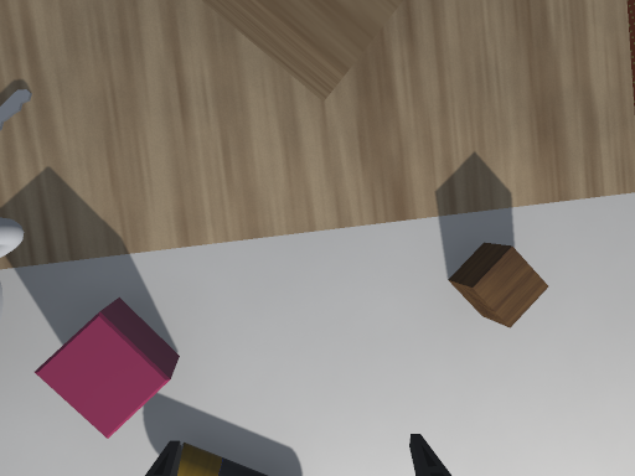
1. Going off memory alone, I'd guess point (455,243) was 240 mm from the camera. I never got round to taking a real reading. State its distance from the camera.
Around 271 mm.
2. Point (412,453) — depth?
Around 131 mm.
